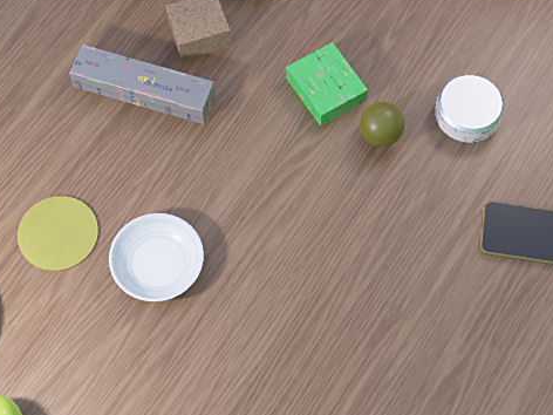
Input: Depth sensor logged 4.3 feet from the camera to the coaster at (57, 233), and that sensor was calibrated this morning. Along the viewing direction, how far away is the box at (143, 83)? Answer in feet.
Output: 4.5 feet
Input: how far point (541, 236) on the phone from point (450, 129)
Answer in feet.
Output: 0.6 feet
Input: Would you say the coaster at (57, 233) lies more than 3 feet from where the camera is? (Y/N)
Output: Y
